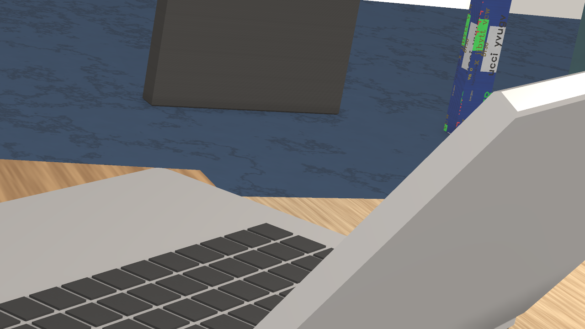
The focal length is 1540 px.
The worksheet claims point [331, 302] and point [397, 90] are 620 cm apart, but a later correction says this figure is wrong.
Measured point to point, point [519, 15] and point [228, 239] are 561.9 cm apart.
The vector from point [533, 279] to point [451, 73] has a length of 425.6 cm.
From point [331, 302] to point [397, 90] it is 410.5 cm.
